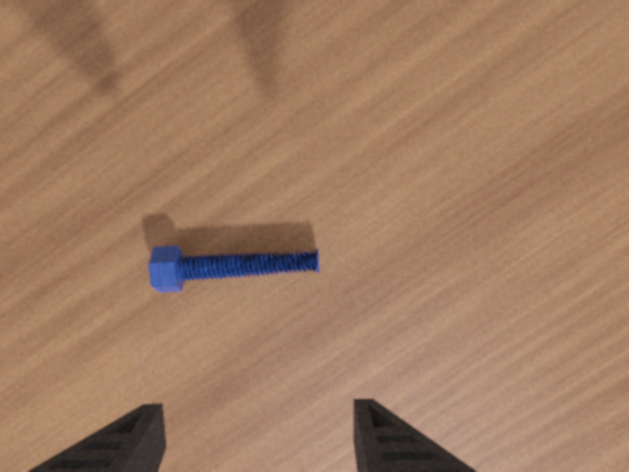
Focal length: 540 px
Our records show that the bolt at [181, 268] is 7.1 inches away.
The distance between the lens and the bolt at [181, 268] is 7.1 inches.
